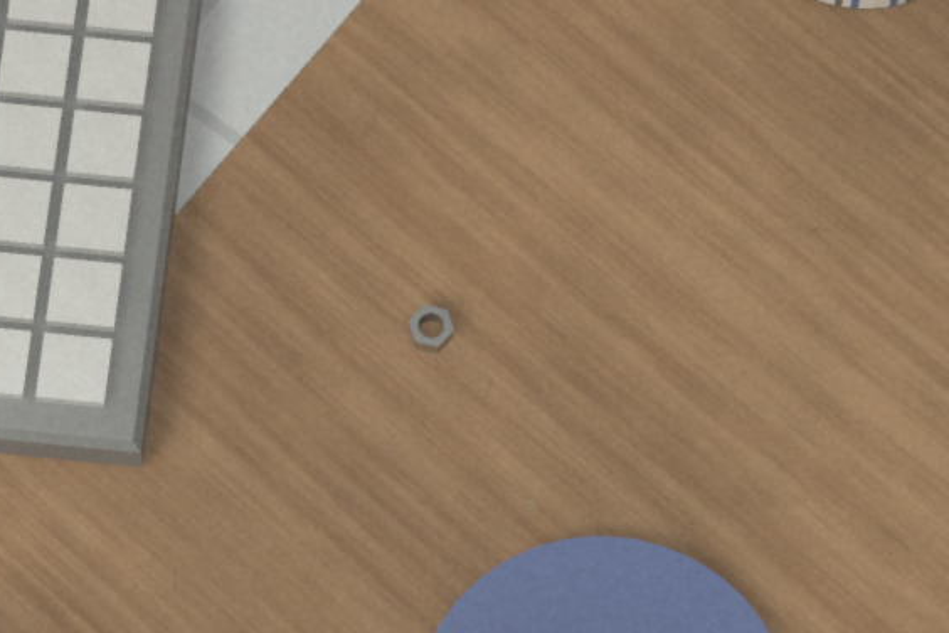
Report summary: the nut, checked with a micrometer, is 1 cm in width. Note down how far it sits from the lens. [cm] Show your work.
True size ≈ 1.0 cm, as given
Opposite edges: (409, 329), (453, 329)
Size in pixels = 453 - 409 = 44 px
Focal length ≈ 4840 px
Distance from the camera = focal length * true size / size in pixels = 4840 * 1.0 / 44 = 110.0 cm
